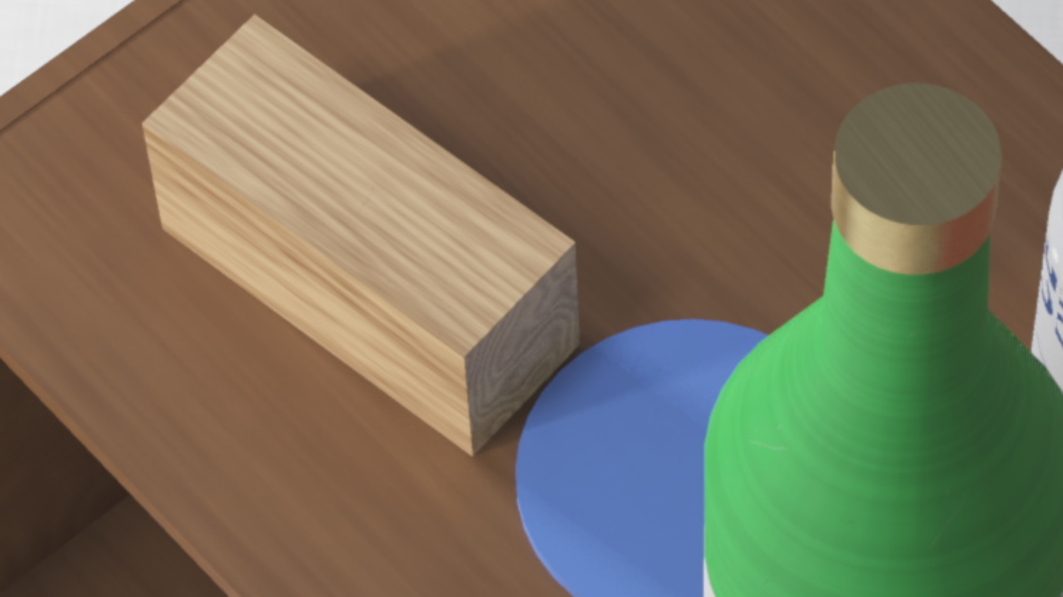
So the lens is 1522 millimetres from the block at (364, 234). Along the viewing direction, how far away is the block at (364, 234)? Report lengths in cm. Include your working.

Depth = 152.2 cm, as given
No estimate is needed, so the answer is 152.2 cm.
